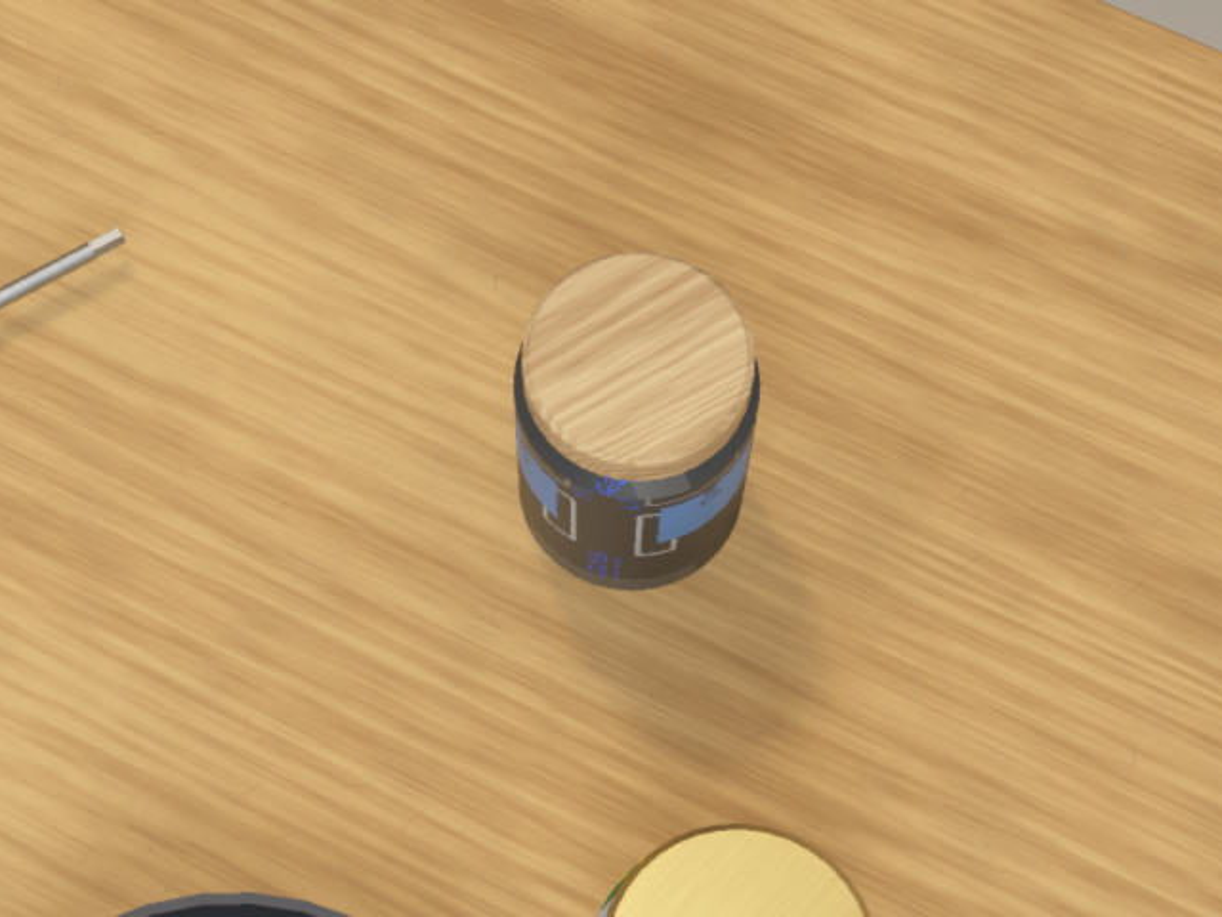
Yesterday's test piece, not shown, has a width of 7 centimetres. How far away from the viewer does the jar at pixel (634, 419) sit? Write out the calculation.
Physical size ≈ 6.2 cm
Edge pixels: (516, 420), (755, 420)
Apparent size = 755 - 516 = 239 px
Focal length ≈ 2650 px
Distance = focal length * physical size / apparent size = 2650 * 6.2 / 239 = 68.7 cm
